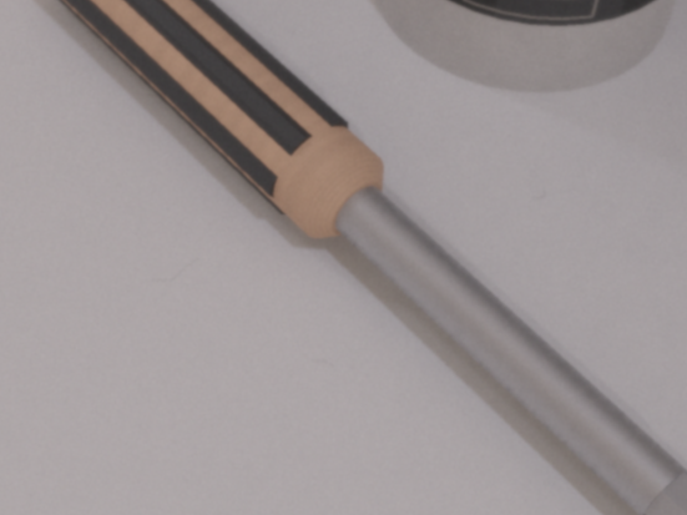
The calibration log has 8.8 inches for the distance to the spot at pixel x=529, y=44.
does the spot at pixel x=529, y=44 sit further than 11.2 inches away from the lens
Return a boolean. false
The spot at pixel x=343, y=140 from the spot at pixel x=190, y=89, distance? 0.9 inches
